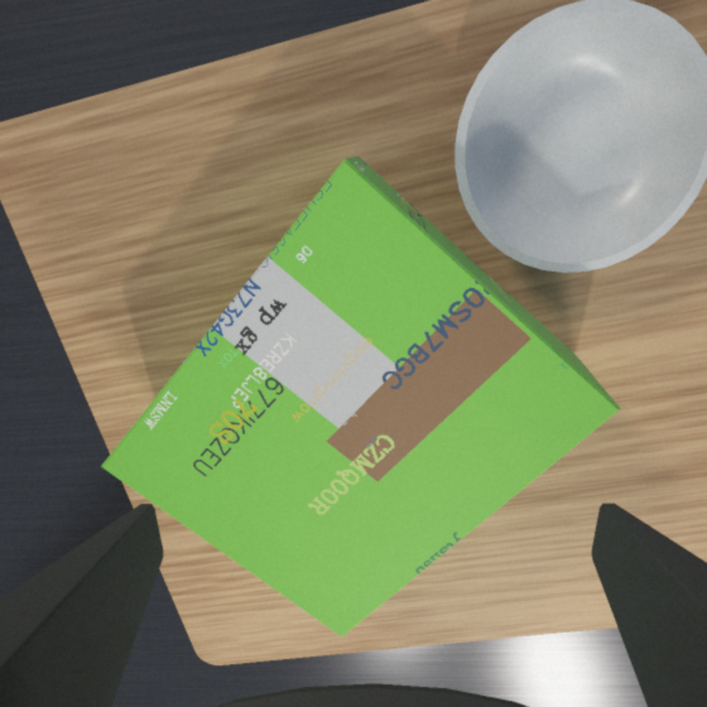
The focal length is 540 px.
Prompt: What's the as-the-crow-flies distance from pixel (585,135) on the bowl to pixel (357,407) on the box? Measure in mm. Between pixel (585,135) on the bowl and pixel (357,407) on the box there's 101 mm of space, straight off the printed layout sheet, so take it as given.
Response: 101 mm

